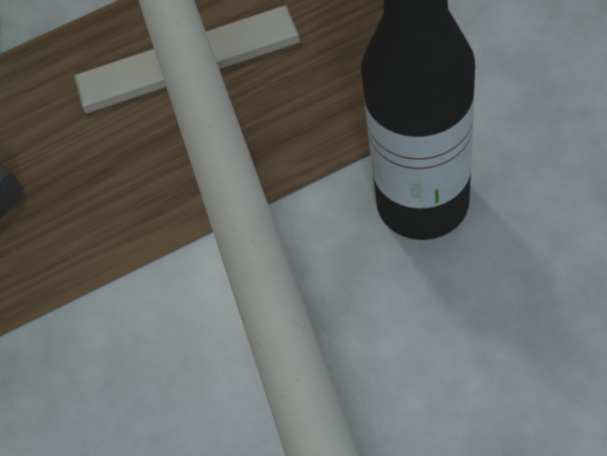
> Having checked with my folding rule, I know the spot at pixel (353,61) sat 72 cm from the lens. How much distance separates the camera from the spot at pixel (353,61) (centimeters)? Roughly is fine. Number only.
72
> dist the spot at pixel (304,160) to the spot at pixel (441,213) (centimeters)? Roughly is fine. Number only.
11
